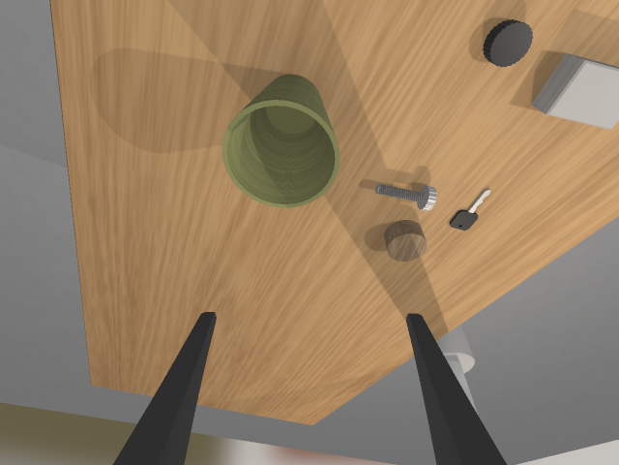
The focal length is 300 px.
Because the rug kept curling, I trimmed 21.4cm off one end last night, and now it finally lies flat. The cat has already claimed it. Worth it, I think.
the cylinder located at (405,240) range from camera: 32cm
